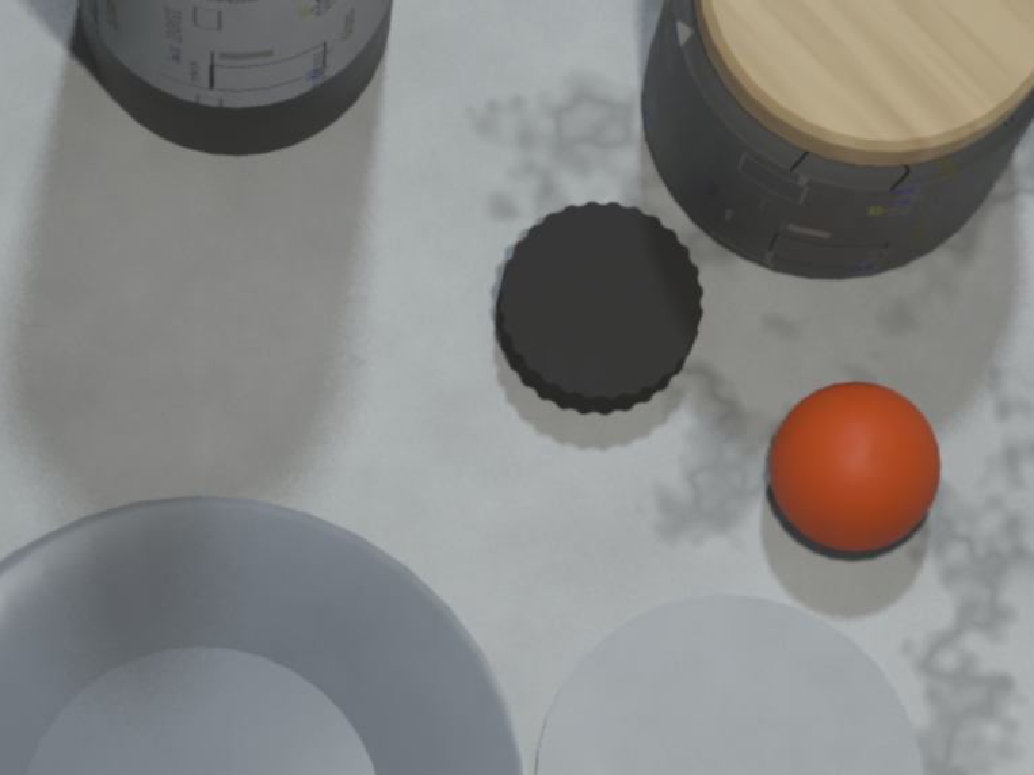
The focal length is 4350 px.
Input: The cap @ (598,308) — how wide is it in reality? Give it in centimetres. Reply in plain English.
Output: The span of the cap @ (598,308) from edge to edge is 4.8 centimeters.
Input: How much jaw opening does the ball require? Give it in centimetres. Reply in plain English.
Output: For the ball, the width is 3.9 centimeters.
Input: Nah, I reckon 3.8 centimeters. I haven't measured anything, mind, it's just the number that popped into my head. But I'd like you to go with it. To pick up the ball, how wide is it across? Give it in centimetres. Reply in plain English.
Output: The true width of the ball is 3.9 centimeters.
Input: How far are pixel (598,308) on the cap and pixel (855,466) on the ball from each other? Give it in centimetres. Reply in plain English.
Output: The segment joining pixel (598,308) on the cap and pixel (855,466) on the ball has a length of 7.4 centimeters.
